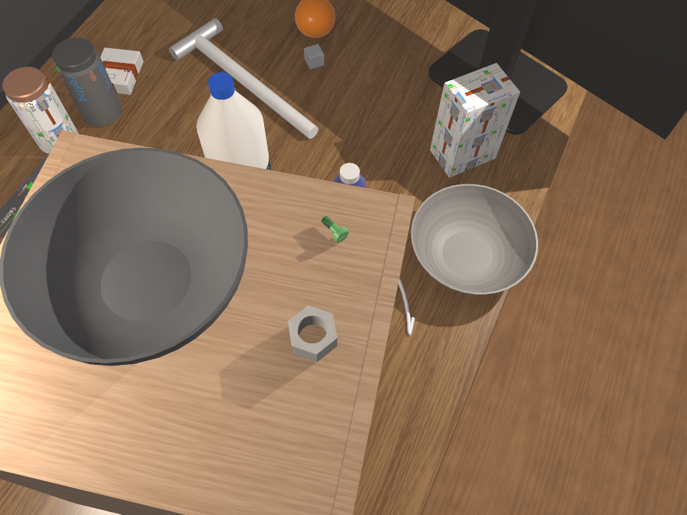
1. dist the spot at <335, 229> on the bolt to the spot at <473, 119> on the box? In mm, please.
about 461 mm
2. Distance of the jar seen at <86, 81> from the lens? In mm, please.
about 1021 mm
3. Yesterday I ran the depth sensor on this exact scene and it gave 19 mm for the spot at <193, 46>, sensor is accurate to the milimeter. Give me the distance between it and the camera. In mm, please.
That 19 mm doesn't fit this picture. I'd estimate 1195 mm.
